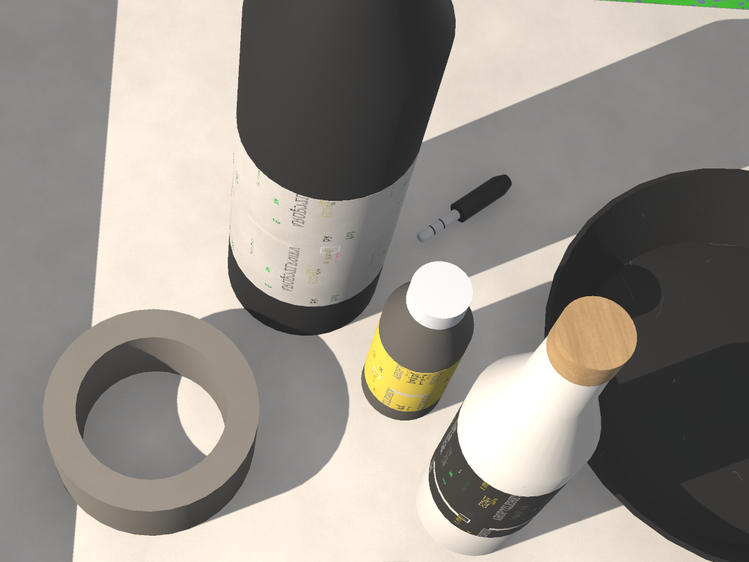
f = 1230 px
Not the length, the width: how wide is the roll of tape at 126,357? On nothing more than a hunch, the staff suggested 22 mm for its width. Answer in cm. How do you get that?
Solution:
Depth ≈ 61.6 cm
Edges: (43, 422), (257, 422)
Size in the image = 257 − 43 = 214 px
Actual size = depth × size in the image ÷ focal length = 61.6 × 214 ÷ 1230 = 10.7 cm
